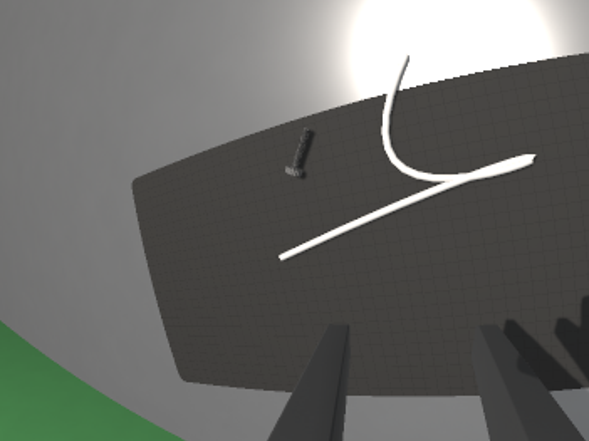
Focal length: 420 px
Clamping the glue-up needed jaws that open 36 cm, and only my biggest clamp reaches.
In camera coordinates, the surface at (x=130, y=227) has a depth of 49 cm.
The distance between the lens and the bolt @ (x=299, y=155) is 34 cm.
